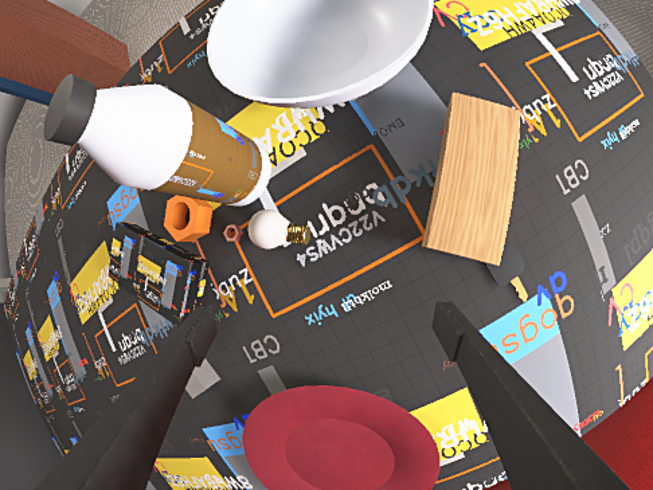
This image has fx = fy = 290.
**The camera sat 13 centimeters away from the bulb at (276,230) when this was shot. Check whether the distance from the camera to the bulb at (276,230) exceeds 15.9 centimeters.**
No

